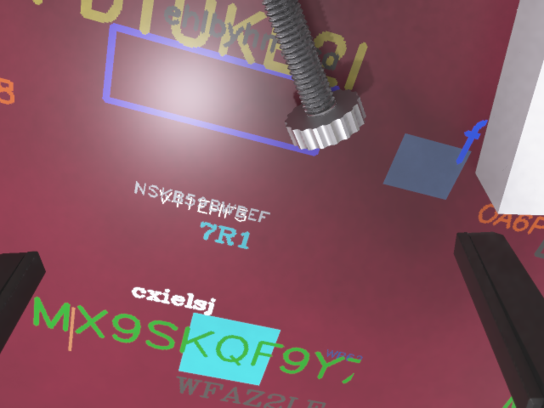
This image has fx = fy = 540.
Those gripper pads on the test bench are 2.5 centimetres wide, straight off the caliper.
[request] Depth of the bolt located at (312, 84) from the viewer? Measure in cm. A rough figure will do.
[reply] Approximately 25 centimetres.
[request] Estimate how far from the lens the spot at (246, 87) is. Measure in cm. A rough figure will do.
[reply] Approximately 28 centimetres.
